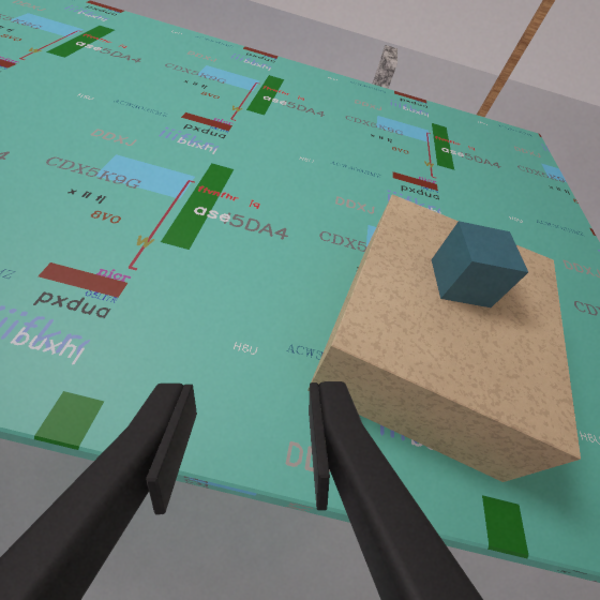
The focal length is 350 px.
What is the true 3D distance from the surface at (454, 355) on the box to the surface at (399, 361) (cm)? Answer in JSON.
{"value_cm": 4.3}
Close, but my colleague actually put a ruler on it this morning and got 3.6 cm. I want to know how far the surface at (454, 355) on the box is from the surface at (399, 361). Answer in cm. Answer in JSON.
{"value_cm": 3.6}
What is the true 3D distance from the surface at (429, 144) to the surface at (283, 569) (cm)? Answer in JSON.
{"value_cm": 86}
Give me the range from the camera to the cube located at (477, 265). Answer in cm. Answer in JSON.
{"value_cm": 19.8}
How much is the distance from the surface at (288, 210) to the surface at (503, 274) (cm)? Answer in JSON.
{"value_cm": 20.6}
